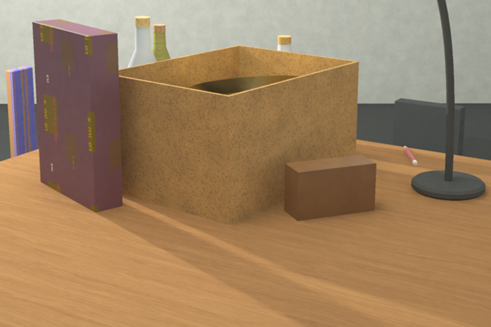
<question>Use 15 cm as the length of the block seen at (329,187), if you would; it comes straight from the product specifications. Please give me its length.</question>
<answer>15 cm.</answer>
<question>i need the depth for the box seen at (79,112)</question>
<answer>145 cm.</answer>
